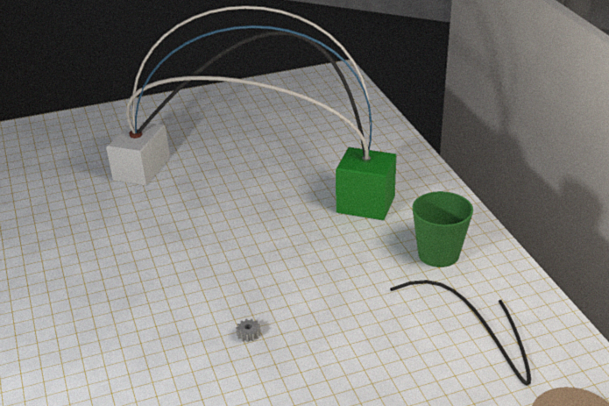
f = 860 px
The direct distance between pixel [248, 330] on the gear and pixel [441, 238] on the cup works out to 29.6 centimetres.
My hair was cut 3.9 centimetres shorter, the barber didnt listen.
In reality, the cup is 7.2 centimetres wide.
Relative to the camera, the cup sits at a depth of 118.2 centimetres.
